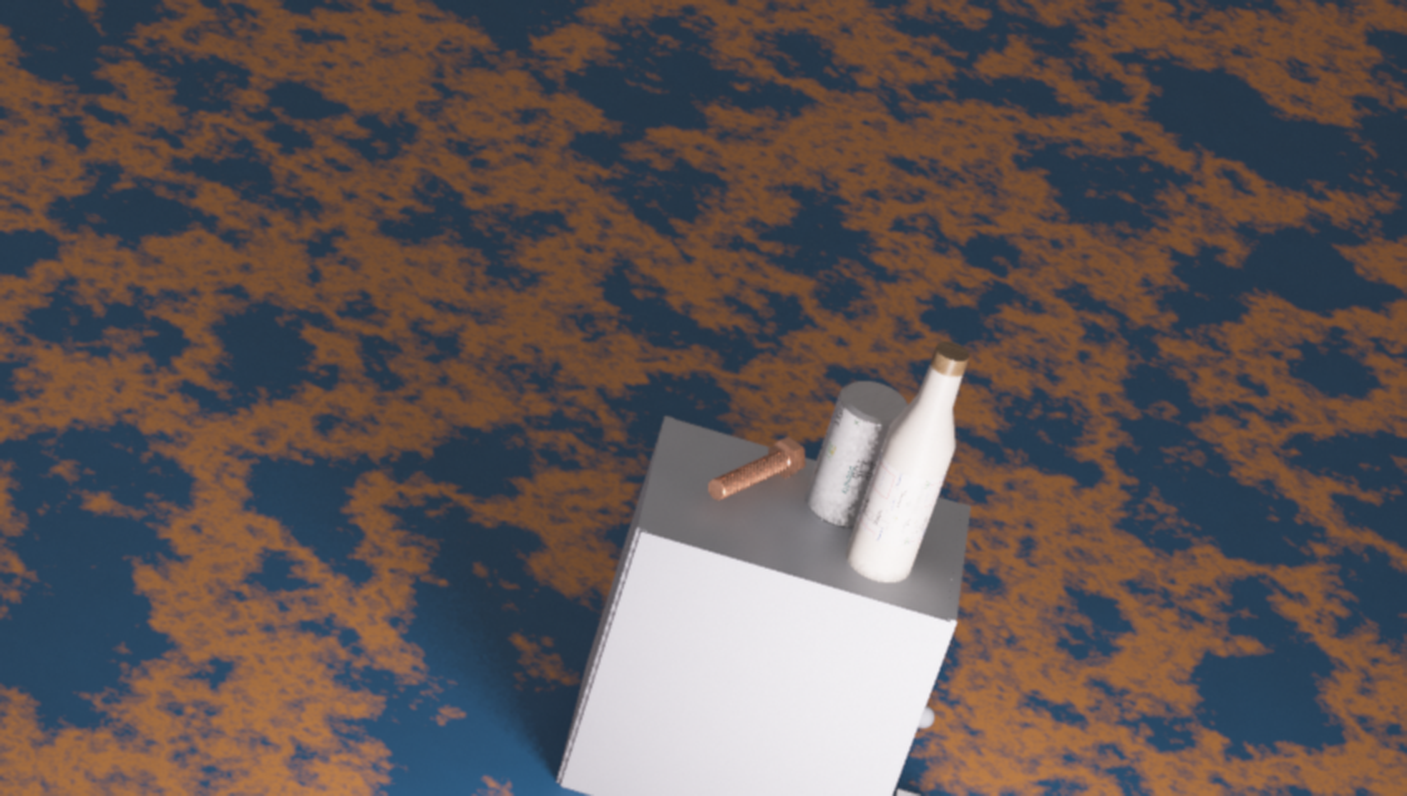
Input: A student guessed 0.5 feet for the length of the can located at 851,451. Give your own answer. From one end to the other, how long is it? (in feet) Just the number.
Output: 0.4
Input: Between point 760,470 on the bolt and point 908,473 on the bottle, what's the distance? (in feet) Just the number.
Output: 0.6
